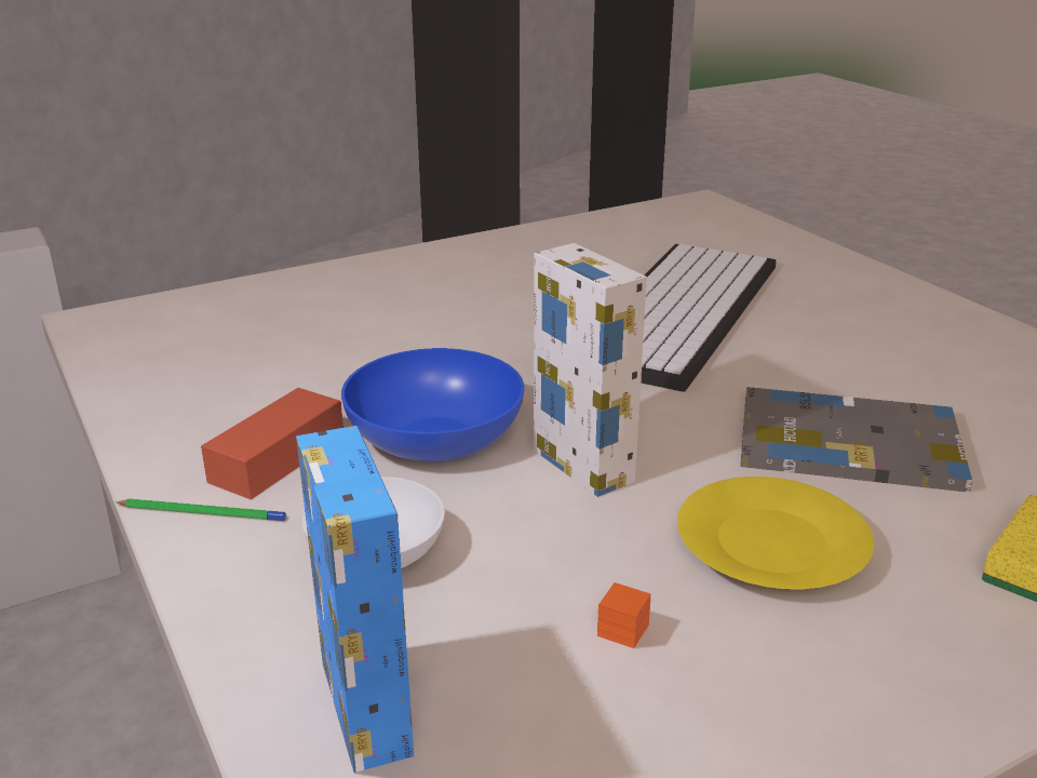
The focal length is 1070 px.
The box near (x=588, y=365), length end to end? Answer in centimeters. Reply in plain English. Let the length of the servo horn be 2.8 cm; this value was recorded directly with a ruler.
Along its longest axis, the box near (x=588, y=365) measures 19.4 cm.
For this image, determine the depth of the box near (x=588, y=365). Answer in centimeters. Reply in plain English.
In camera coordinates, the box near (x=588, y=365) has a depth of 83 cm.
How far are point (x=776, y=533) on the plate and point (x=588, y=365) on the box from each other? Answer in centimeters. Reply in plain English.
The Euclidean distance from point (x=776, y=533) on the plate to point (x=588, y=365) on the box measures 19.3 cm.
